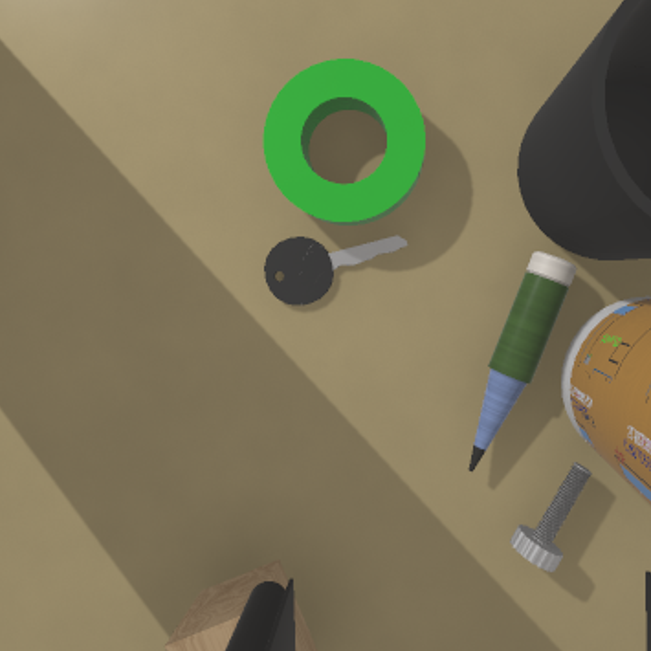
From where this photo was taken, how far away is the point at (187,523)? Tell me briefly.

About 278 millimeters from the camera.

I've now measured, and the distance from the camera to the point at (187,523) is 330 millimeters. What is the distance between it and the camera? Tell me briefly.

330 millimeters, going by the figure you gave.

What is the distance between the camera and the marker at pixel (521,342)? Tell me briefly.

282 millimeters from the camera.

